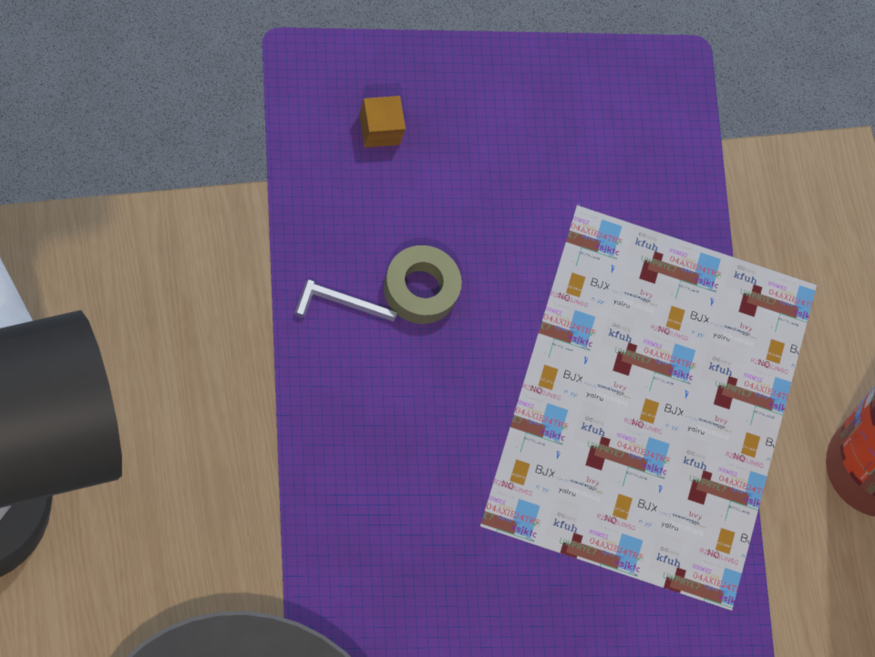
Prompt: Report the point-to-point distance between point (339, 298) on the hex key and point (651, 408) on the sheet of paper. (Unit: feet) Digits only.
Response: 0.9

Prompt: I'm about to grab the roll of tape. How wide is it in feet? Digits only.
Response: 0.2

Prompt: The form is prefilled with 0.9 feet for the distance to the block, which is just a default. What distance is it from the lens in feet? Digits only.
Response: 7.8

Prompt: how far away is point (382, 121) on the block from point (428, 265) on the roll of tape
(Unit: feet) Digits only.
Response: 0.4

